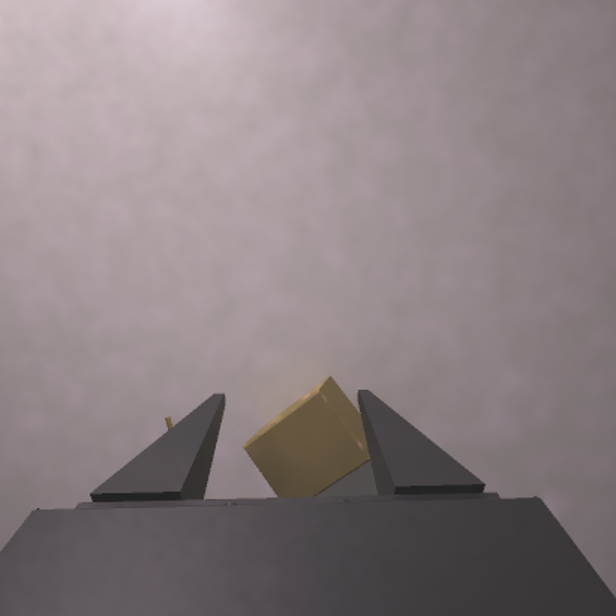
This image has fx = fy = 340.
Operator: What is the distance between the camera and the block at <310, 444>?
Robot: 0.177 metres.
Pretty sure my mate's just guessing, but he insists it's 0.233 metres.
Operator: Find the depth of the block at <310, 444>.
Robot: 0.177 metres.
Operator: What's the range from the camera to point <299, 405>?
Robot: 0.179 metres.
